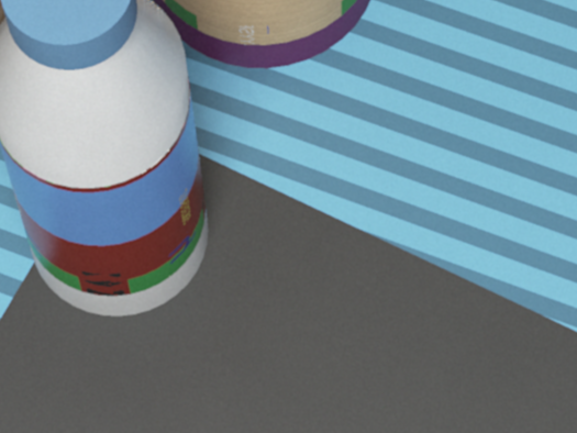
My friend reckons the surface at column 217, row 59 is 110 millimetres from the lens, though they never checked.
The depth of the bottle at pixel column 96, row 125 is 643 millimetres.
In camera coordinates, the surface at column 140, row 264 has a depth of 714 millimetres.
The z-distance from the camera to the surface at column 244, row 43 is 758 millimetres.
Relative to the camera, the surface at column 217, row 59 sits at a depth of 773 millimetres.
